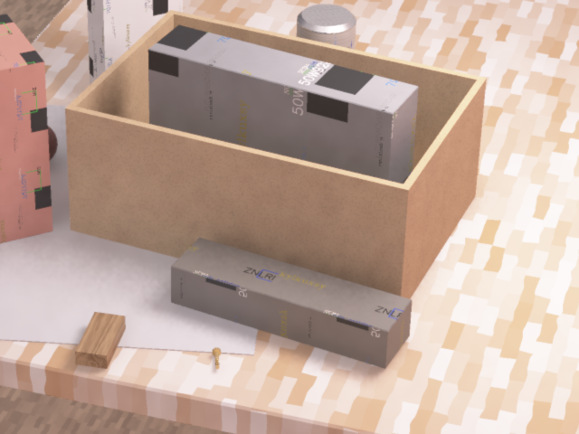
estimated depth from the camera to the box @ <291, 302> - 1.5 m
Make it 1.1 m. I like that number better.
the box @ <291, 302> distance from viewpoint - 1.5 m
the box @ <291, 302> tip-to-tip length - 0.2 m
